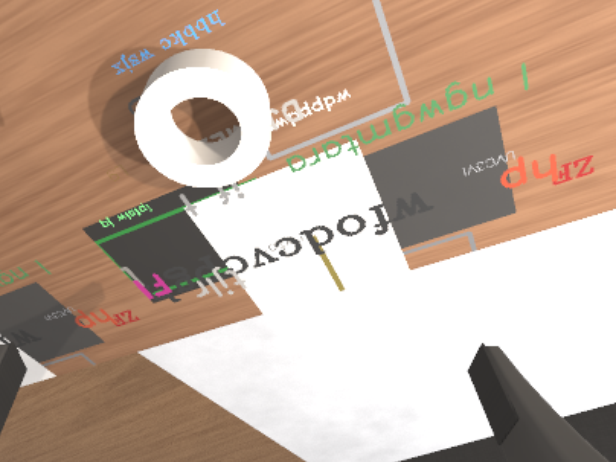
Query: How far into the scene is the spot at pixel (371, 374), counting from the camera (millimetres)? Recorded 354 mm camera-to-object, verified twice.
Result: 354 mm
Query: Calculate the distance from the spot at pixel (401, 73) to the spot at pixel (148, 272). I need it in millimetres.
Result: approximately 173 mm
